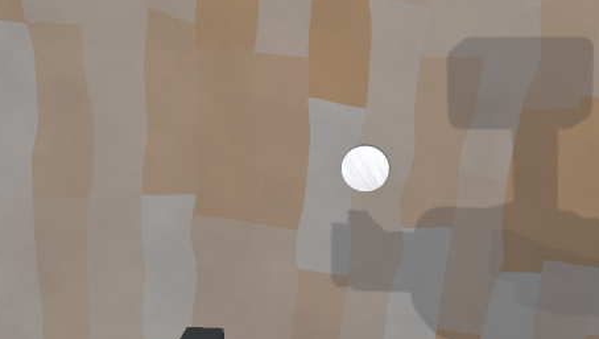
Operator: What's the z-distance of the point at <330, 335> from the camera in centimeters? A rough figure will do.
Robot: 28 cm
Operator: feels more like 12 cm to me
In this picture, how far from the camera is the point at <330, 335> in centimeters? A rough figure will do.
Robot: 28 cm
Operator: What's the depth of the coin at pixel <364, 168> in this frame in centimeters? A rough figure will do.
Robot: 26 cm
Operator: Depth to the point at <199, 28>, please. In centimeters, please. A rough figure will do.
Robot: 25 cm
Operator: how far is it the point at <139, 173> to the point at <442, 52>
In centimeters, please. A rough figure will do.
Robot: 13 cm
